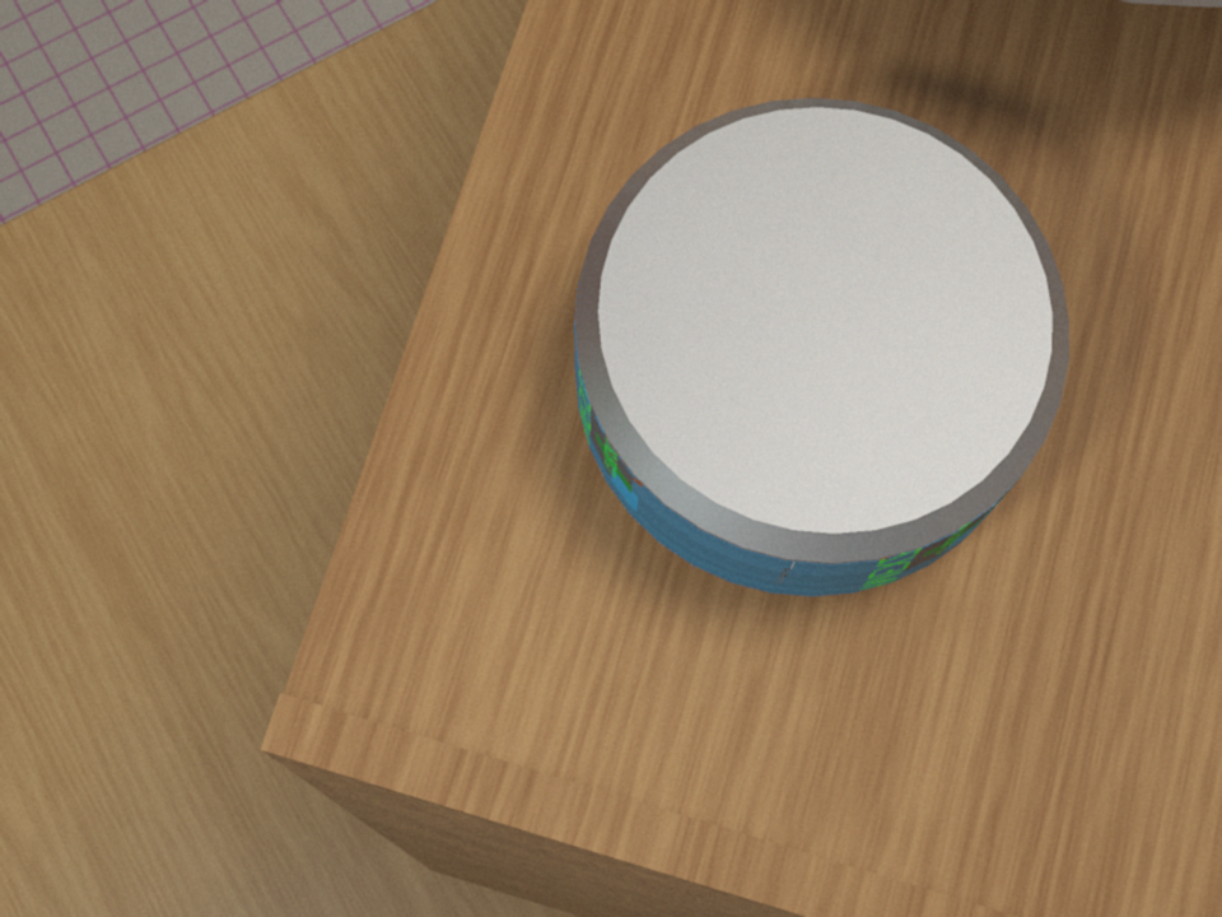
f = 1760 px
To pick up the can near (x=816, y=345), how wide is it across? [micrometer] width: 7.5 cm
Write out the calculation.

Actual size = 7.5 cm, as given
There's nothing to calculate: the width is 7.5 cm.
